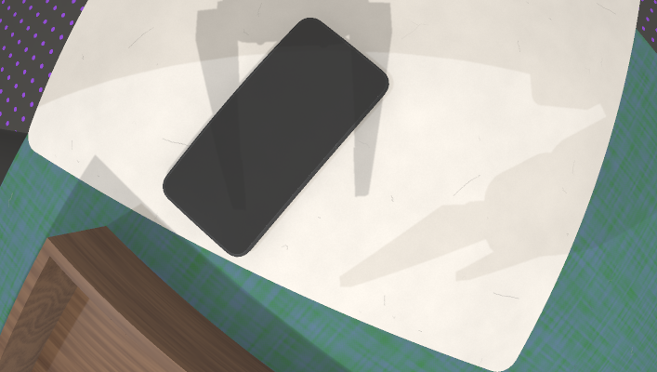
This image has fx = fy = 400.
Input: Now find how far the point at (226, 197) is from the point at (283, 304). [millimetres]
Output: approximately 74 millimeters
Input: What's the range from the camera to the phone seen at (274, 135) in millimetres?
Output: approximately 225 millimeters
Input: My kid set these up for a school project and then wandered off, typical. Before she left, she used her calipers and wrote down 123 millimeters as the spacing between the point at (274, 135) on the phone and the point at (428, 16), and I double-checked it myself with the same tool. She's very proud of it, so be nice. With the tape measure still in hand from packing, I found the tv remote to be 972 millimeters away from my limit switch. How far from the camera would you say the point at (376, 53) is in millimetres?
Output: approximately 232 millimeters
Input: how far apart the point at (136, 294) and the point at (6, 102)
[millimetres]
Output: approximately 1266 millimeters
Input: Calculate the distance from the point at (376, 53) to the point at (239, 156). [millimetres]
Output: approximately 103 millimeters
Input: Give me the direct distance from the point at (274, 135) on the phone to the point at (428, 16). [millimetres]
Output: 123 millimeters
